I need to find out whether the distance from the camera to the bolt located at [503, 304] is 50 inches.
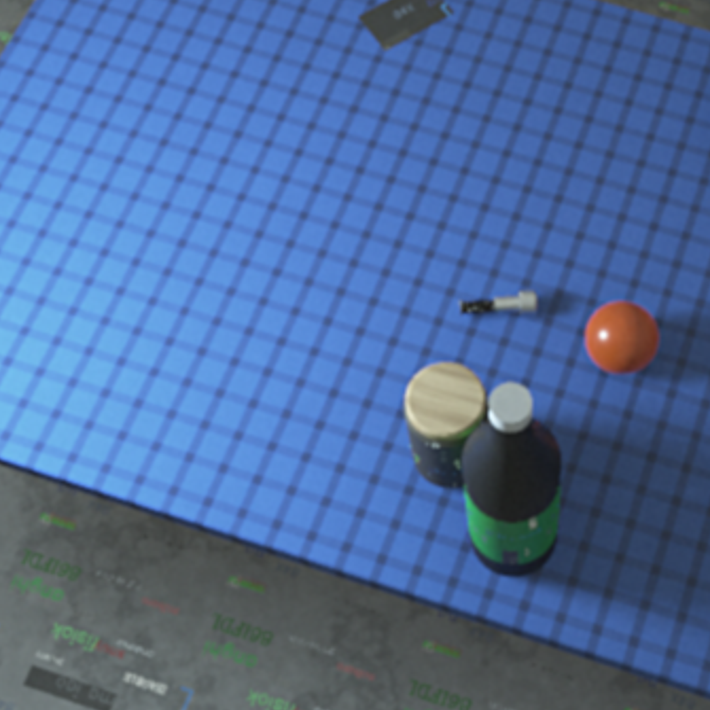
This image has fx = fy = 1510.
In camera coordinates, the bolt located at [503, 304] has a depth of 55 inches.
